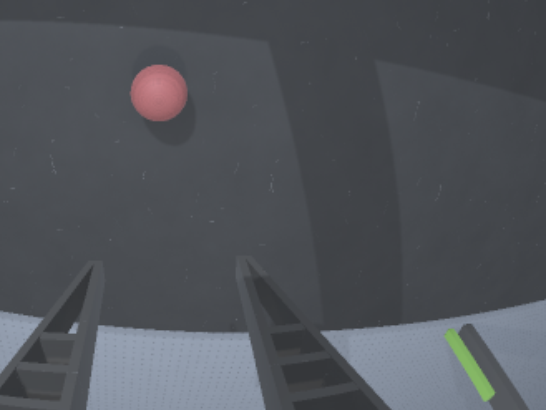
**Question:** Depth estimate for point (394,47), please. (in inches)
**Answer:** 13 inches.

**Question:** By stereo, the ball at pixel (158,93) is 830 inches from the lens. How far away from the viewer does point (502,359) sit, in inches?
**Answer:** Close to 88 inches.

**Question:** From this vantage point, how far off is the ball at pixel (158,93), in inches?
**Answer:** 830 inches can't be right. It looks like about 10 inches.

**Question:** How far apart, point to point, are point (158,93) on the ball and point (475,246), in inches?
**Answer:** They're about 17 inches apart.

